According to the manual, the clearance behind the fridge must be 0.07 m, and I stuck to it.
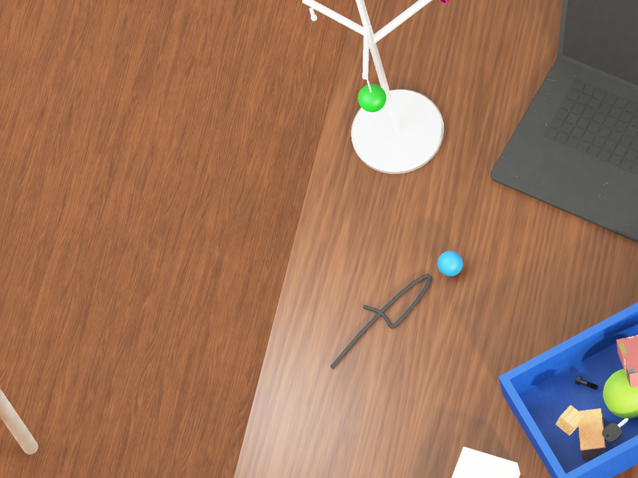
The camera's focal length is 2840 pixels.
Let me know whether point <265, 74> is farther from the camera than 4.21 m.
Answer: yes
